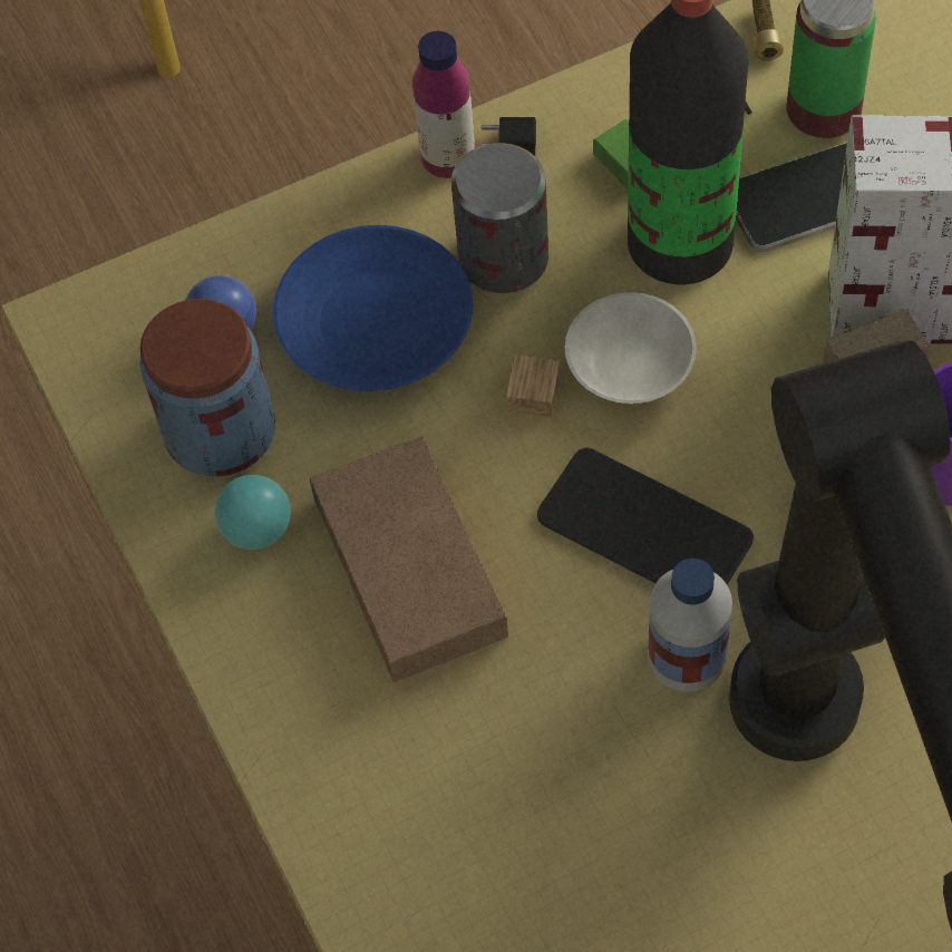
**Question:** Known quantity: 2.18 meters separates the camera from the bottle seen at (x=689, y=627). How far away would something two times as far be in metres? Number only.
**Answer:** 4.36

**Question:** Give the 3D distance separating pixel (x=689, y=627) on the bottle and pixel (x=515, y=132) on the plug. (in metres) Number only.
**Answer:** 0.7

